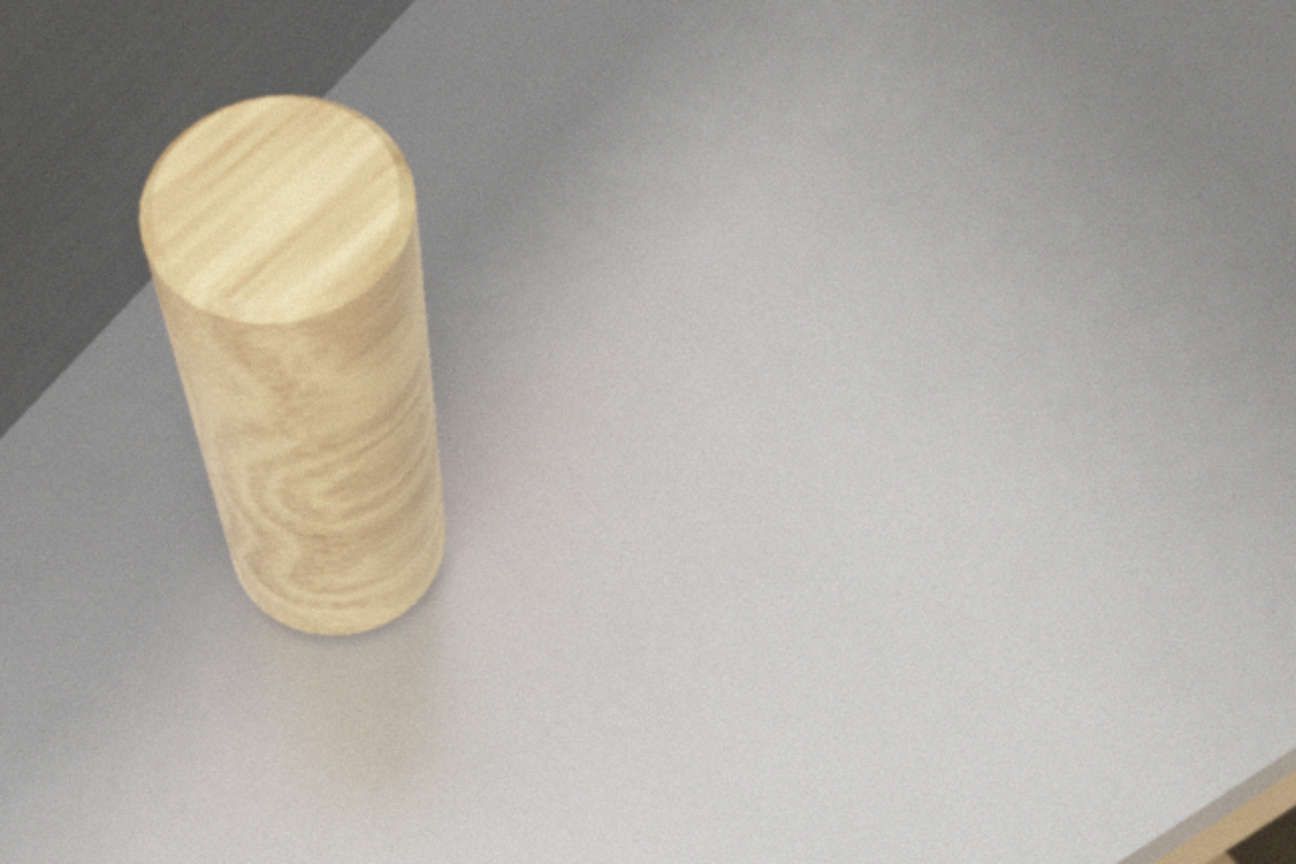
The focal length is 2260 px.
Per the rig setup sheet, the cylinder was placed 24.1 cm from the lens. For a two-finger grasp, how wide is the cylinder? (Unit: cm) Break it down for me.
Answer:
Distance from the camera ≈ 24.1 cm (your figure)
Edge pixels: (187, 394), (425, 335)
Size in pixels = sqrt((425 - 187)^2 + (394 - 335)^2) = 245 px
True size = distance from the camera * size in pixels / focal length = 24.1 * 245 / 2260 = 2.6 cm
